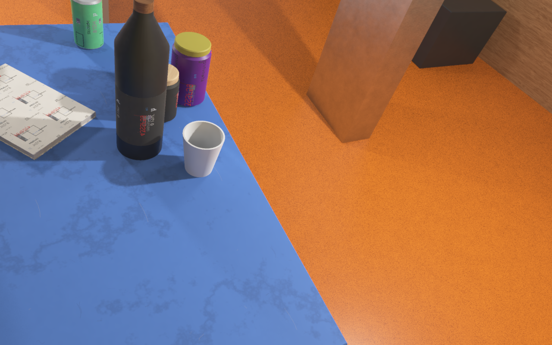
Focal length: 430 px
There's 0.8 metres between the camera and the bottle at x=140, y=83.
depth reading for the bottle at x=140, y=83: 0.8 metres
